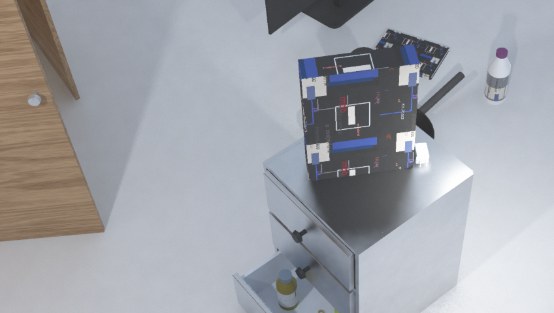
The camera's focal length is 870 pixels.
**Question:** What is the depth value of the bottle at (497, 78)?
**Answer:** 2.35 m

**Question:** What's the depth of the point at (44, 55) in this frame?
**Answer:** 2.7 m

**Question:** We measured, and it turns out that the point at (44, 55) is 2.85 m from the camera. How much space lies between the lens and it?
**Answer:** 2.85 m

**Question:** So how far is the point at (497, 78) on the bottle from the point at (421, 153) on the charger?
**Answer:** 0.73 m

